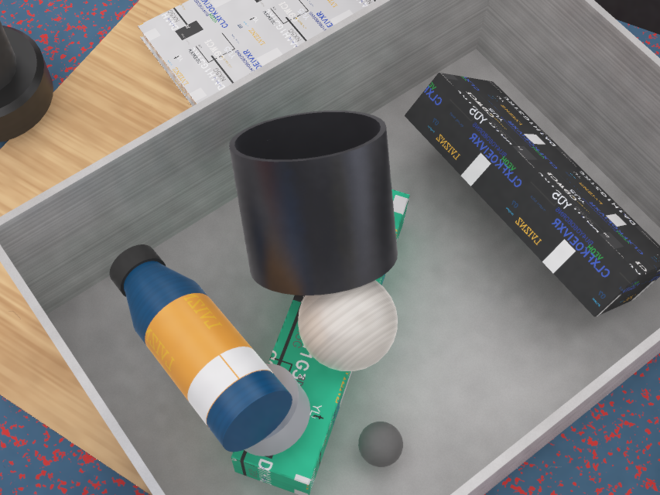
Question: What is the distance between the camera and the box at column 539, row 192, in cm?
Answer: roughly 54.2 centimeters

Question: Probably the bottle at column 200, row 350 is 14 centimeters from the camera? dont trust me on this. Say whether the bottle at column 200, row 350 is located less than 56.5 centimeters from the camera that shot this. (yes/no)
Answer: yes

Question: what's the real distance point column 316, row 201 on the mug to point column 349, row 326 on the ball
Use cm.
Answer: roughly 7.2 centimeters

